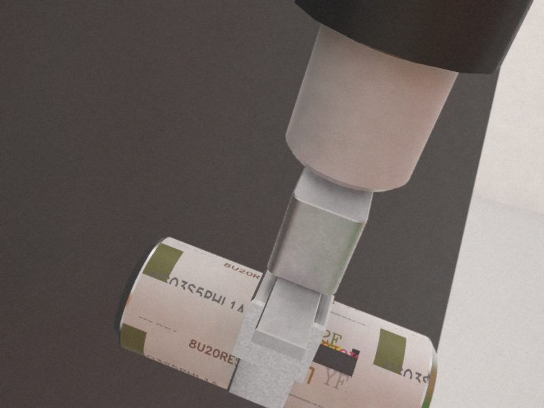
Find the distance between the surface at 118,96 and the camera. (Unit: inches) 12 inches
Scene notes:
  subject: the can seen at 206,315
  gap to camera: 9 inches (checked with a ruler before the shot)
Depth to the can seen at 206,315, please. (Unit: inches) 9 inches
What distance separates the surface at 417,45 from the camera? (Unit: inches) 6 inches
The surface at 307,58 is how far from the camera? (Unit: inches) 17 inches
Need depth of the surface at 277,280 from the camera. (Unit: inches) 7 inches
